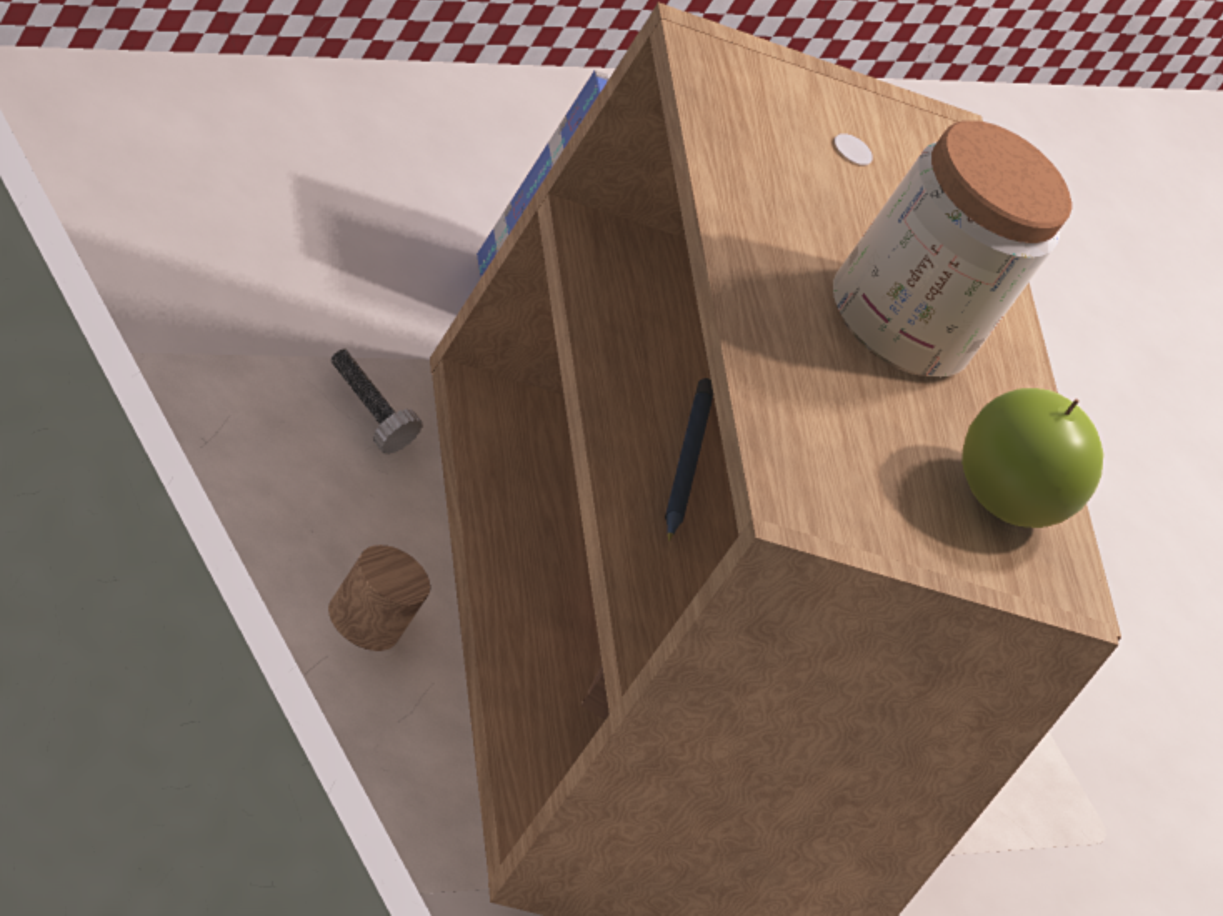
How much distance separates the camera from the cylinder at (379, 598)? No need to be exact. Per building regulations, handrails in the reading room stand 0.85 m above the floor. about 2.4 m
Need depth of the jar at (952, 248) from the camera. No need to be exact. about 2.2 m
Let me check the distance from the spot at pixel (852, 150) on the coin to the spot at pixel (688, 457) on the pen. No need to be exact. about 0.2 m
